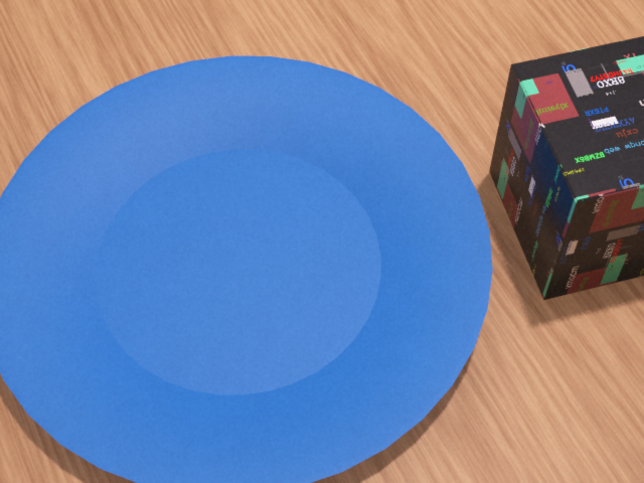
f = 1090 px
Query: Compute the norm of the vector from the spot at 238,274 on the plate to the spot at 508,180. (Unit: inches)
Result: Straight line: 4.9 inches.
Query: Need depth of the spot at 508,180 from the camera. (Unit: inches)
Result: Somewhere near 18.7 inches.
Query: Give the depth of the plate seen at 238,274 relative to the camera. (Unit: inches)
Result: Approximately 18.4 inches.
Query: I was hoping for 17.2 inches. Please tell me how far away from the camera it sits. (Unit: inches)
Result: It's about 18.4 inches away.
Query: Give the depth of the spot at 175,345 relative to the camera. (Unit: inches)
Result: About 17.7 inches from the camera.
